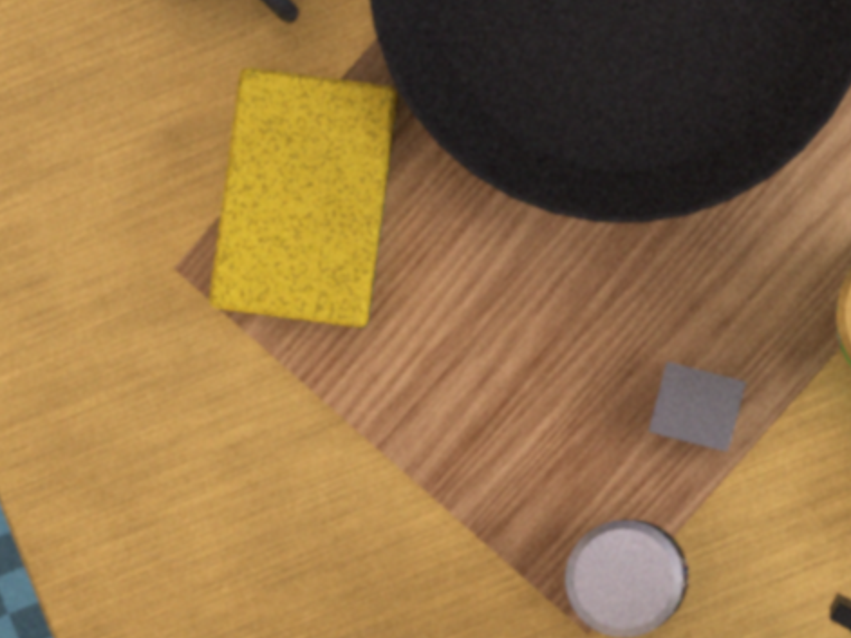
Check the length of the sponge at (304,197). 0.11 metres
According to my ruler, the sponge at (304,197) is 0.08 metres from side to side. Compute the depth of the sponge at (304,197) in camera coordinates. 3.19 metres
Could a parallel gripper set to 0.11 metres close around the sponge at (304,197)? Yep
